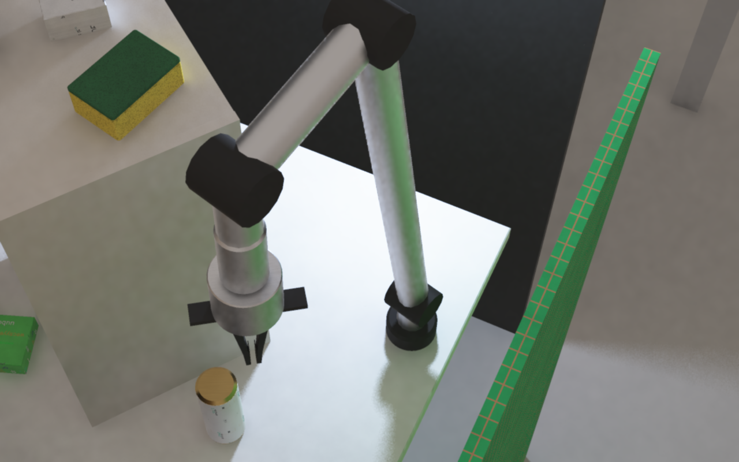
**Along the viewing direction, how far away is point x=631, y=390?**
around 248.7 cm

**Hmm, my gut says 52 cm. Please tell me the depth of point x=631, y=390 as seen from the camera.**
around 248.7 cm

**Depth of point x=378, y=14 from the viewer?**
around 96.4 cm

